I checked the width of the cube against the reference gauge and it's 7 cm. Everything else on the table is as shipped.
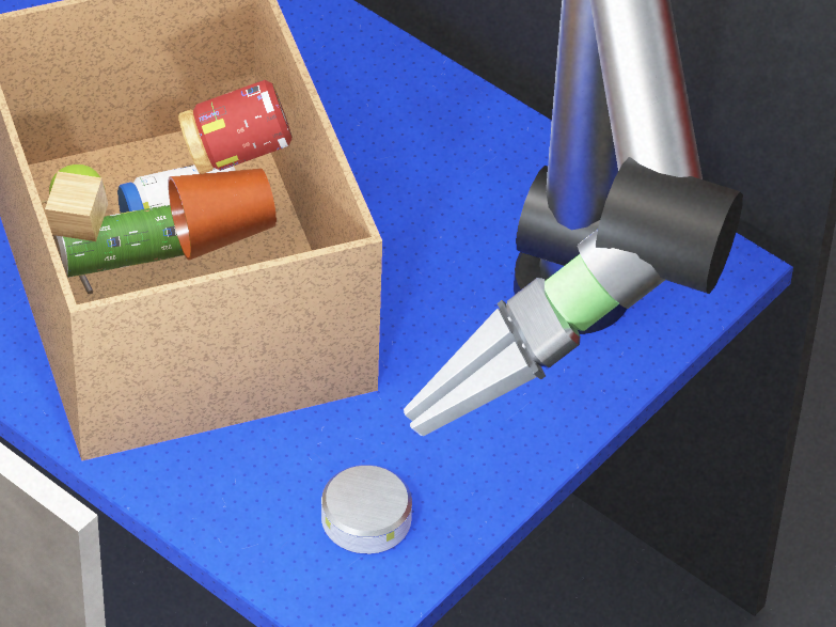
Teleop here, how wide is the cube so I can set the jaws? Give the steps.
Physical size = 7.0 cm (your figure)
No estimate is needed, so the answer is 7.0 cm.
